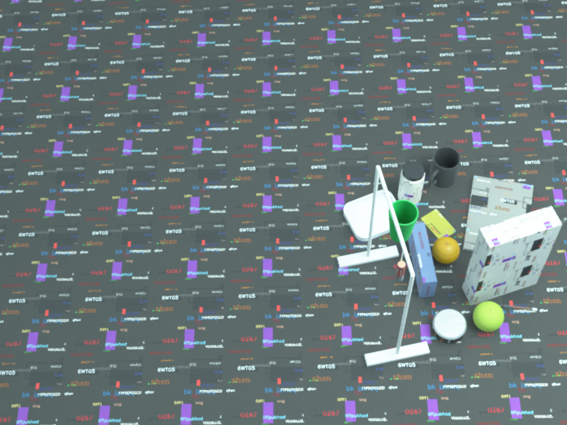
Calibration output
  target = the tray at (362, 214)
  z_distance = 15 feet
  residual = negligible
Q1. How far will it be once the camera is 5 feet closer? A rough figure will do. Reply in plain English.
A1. That comes to 10 feet.

